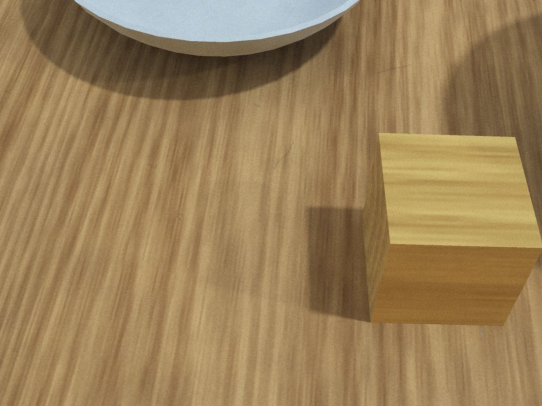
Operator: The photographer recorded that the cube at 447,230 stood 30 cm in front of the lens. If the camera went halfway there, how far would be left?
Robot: 15 cm.
